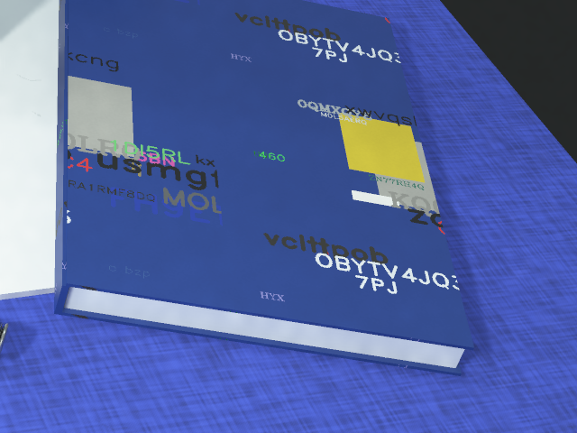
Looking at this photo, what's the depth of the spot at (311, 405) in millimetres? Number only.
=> 472
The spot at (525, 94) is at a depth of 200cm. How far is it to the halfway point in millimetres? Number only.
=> 1000
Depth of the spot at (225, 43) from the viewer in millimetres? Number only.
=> 565
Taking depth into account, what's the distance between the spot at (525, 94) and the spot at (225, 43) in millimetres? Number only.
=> 1468
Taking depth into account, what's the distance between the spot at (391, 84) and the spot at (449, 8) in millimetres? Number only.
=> 1555
